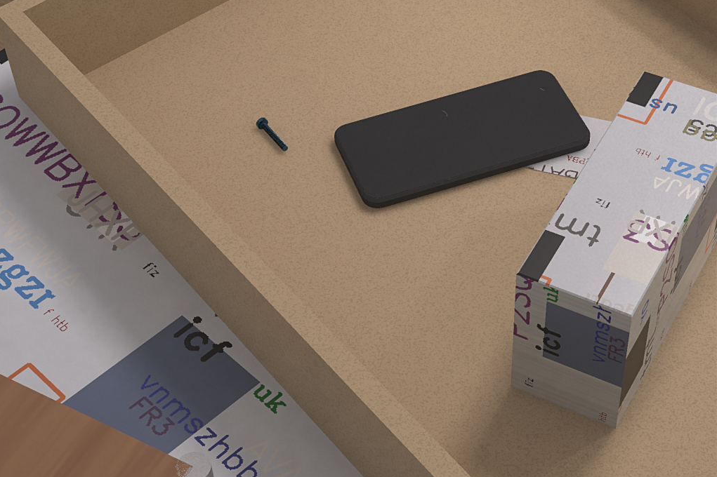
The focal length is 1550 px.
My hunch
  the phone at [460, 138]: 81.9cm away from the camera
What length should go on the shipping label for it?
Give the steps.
Distance from the camera ≈ 96.3 cm
Edges: (348, 170), (573, 105)
Apparent span = √((573 - 348)² + (170 - 105)²) = 234 px
Real span = distance from the camera · apparent span / focal length = 96.3 · 234 / 1550 = 14.5 cm
